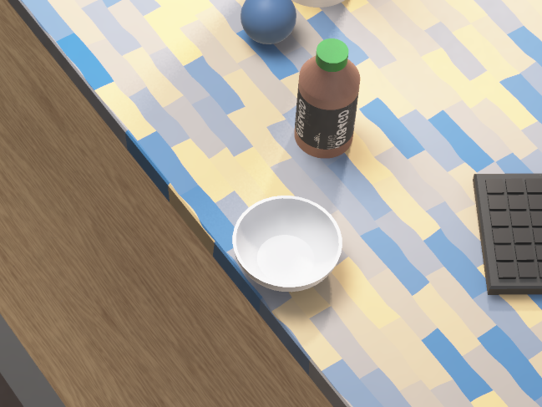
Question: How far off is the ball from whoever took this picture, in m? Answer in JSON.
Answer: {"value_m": 1.9}

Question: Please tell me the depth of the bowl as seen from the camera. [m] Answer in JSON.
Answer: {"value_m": 1.79}

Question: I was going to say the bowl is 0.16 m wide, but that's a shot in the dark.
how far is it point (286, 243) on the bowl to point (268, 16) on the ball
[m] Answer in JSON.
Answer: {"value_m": 0.25}

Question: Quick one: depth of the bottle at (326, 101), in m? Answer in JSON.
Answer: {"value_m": 1.78}

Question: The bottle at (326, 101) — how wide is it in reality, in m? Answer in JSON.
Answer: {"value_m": 0.06}

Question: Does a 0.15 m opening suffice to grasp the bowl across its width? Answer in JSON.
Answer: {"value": true}

